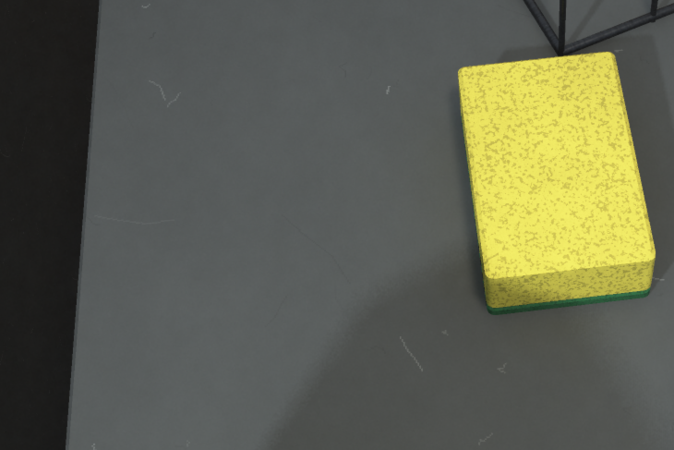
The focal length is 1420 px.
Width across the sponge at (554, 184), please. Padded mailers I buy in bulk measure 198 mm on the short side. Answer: 75 mm
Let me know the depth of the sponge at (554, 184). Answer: 623 mm
